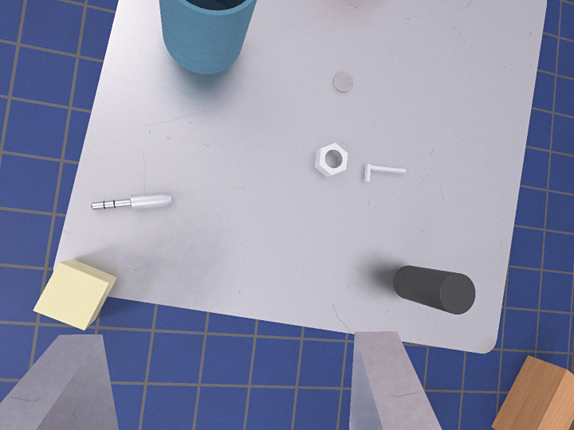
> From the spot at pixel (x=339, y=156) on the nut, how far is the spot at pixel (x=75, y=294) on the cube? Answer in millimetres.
The straight-line distance between the spot at pixel (x=339, y=156) on the nut and the spot at pixel (x=75, y=294) on the cube is 241 mm.
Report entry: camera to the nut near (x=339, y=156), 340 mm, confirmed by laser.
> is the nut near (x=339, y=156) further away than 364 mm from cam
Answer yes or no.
No
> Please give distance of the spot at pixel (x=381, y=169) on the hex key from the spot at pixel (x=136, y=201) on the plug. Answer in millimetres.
Taking depth into account, the spot at pixel (x=381, y=169) on the hex key and the spot at pixel (x=136, y=201) on the plug are 201 mm apart.
